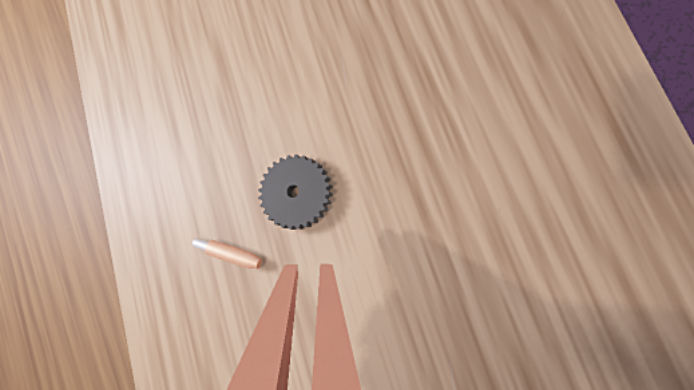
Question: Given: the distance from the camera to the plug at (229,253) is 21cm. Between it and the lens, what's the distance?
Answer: 21cm

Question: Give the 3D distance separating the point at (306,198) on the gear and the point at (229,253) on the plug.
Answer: around 5.3cm

